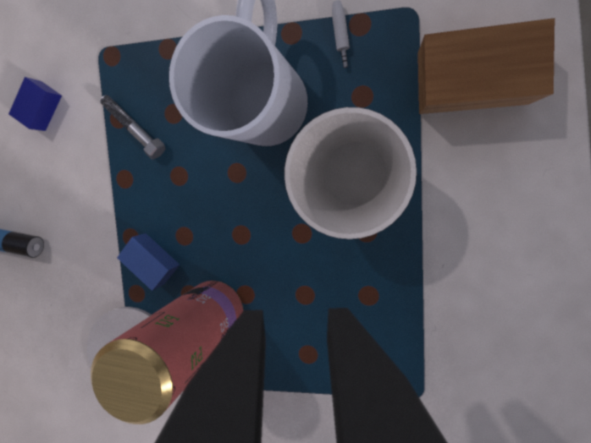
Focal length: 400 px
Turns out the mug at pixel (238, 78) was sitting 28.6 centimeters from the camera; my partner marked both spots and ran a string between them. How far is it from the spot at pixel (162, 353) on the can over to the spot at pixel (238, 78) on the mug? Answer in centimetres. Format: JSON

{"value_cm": 19.3}

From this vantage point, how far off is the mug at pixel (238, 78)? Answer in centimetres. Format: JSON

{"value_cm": 28.6}

